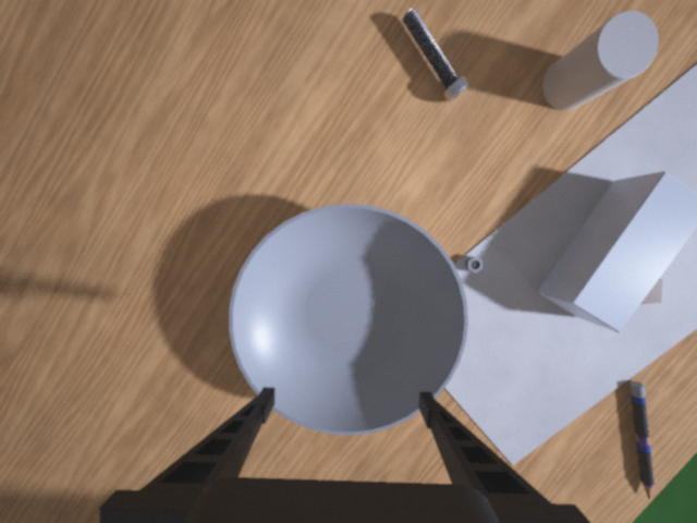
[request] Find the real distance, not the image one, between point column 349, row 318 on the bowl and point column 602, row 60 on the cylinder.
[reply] Somewhere around 267 millimeters.
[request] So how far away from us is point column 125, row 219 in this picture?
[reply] Somewhere near 240 millimeters.
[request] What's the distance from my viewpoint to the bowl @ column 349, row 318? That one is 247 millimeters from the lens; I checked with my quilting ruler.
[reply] 247 millimeters.
